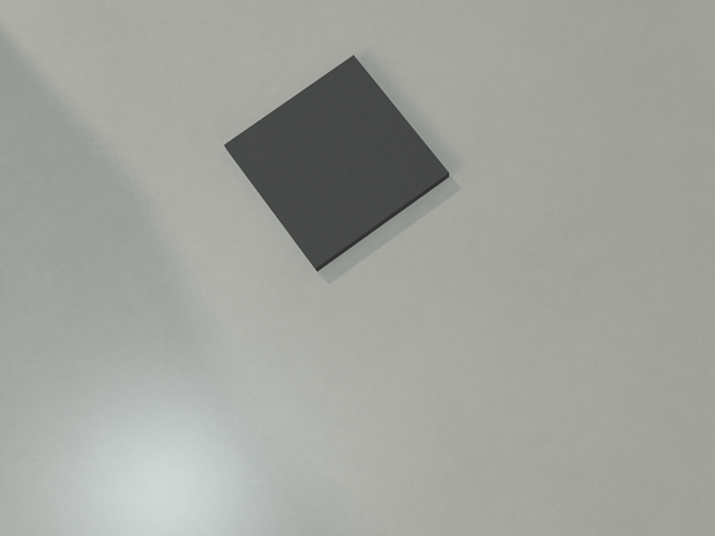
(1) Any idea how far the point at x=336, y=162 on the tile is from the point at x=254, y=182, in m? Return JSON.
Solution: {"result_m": 0.024}
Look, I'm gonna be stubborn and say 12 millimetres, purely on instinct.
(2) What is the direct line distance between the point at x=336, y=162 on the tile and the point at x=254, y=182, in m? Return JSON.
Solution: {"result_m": 0.024}
